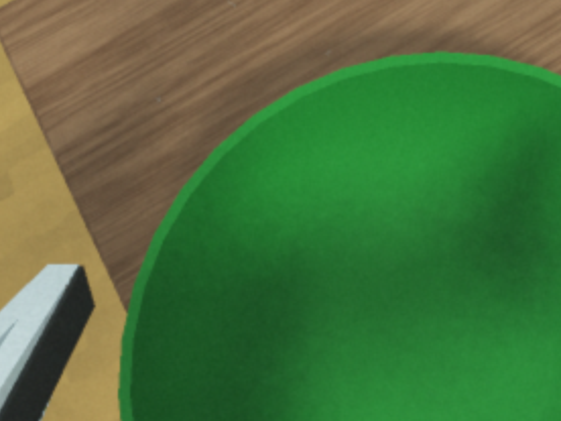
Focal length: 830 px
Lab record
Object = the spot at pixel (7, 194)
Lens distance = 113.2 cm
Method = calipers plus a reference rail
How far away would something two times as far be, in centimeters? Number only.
226.4

